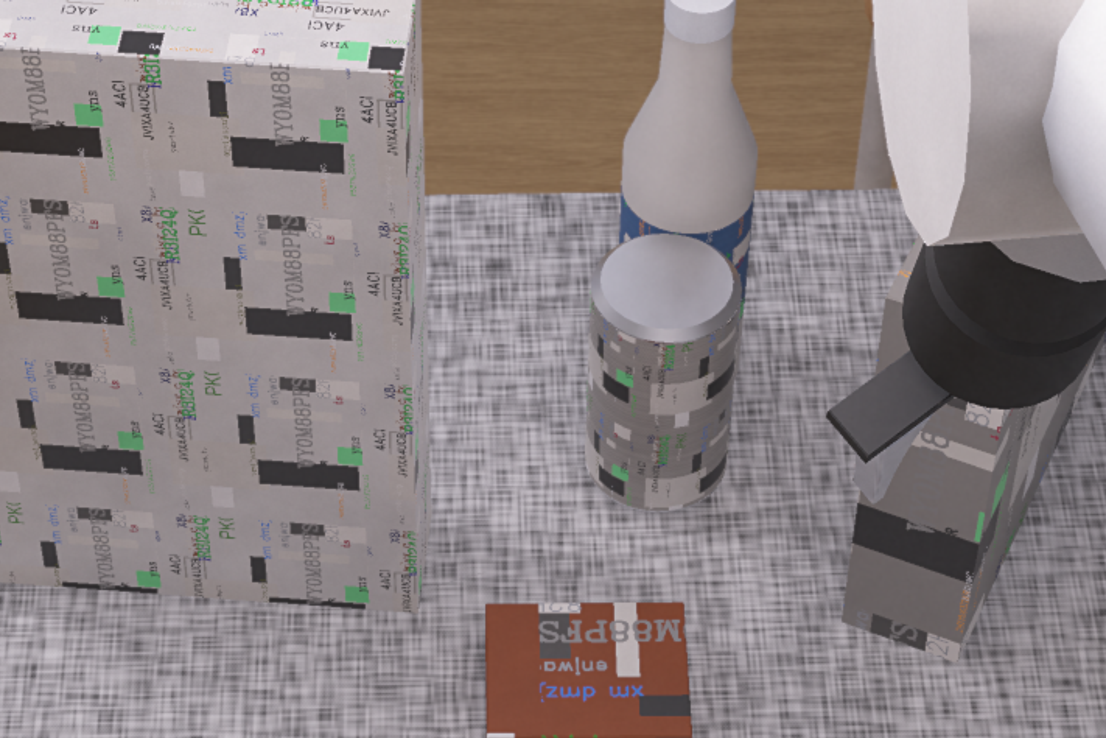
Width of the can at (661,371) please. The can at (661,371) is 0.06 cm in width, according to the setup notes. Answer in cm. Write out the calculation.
0.06 cm can't be right, so I'll go by the picture.
Depth: about 140.7 cm
Edge pixels: (588, 367), (734, 378)
Apparent span = sqrt((734 - 588)^2 + (378 - 367)^2) = 146 px
Focal length: about 3170 px
Physical span = depth * apparent span / focal length = 140.7 * 146 / 3170 = 6.5 cm
